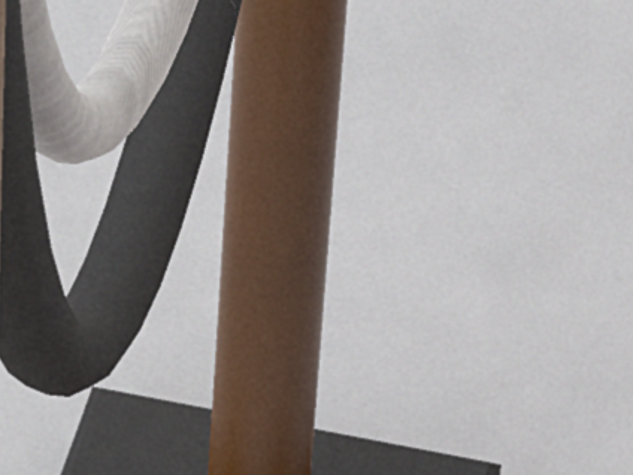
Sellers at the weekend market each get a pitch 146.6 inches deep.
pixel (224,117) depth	41.5 inches
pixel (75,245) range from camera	40.3 inches
